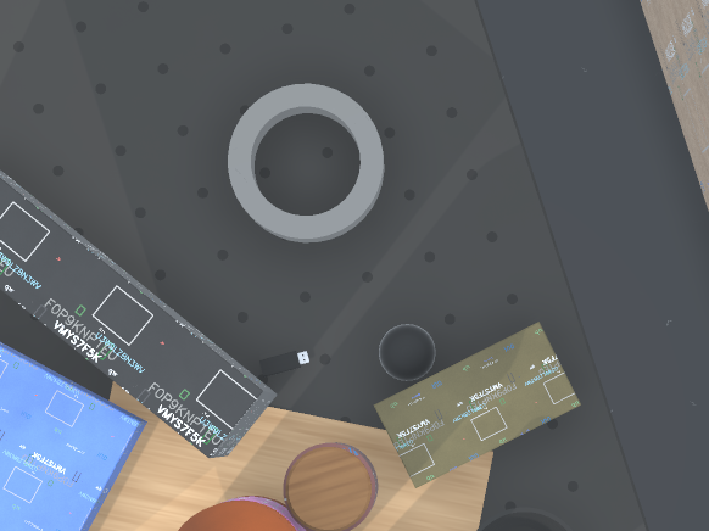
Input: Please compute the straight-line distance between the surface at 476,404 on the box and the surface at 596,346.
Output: Around 0.96 m.
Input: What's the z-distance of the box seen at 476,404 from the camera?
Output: That's 2.21 m.
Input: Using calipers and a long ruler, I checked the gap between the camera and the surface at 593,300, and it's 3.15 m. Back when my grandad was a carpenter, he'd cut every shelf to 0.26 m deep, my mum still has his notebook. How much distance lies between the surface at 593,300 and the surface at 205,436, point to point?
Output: It comes to 1.12 m.
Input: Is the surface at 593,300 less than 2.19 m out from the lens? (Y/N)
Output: N
